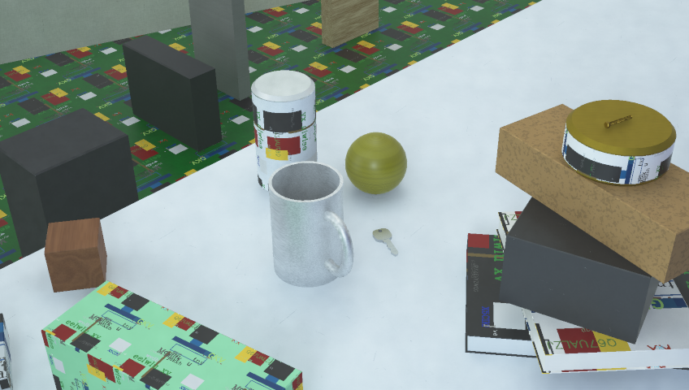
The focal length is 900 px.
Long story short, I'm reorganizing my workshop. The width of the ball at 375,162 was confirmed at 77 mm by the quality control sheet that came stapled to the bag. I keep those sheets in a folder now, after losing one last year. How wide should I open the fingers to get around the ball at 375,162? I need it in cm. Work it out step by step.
Real size ≈ 7.7 cm, as given
No estimate is needed, so the answer is 7.7 cm.
